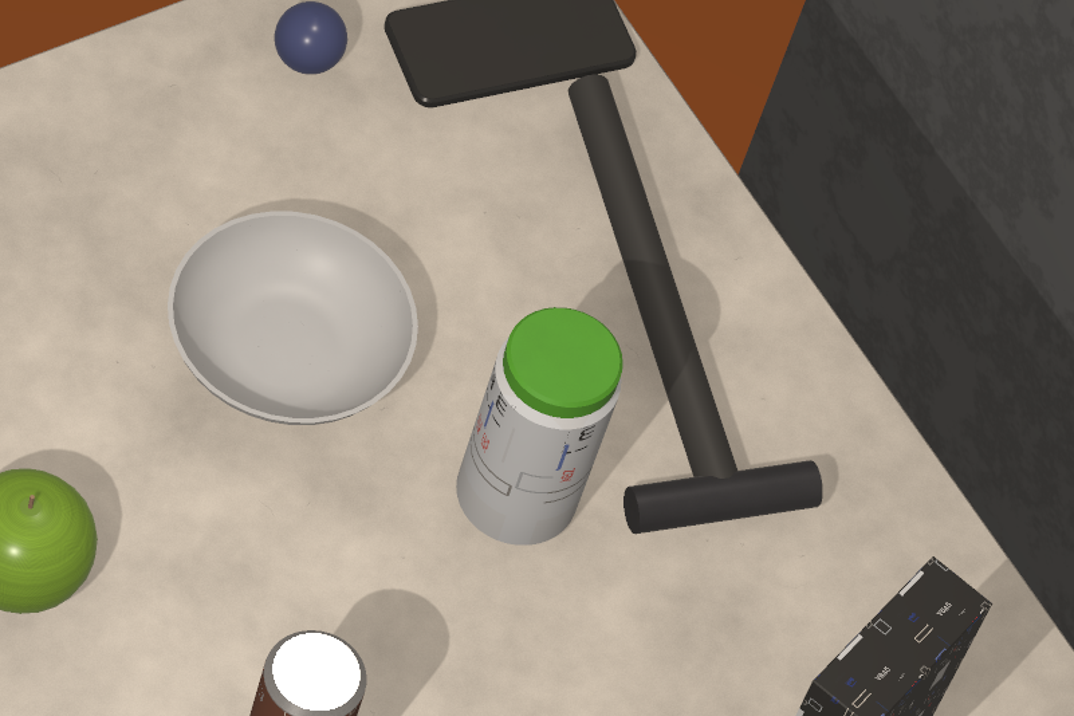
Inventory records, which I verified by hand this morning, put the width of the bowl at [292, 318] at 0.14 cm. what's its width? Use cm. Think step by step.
0.14 cm can't be right, so I'll go by the picture.
Depth: about 268.7 cm
Endpoints: (169, 318), (416, 318)
Apparent size = 416 - 169 = 247 px
Focal length: about 4800 px
Actual size = depth * apparent size / focal length = 268.7 * 247 / 4800 = 13.8 cm
